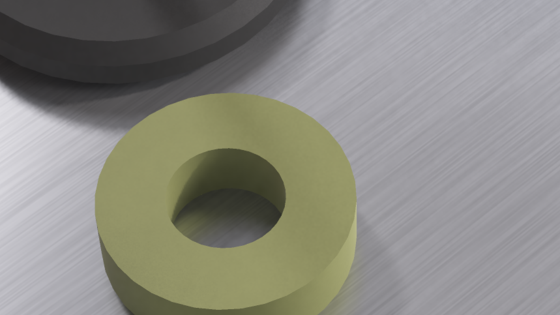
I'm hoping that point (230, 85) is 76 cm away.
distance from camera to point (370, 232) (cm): 57
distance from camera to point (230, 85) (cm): 60
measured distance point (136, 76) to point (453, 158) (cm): 9
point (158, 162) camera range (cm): 56
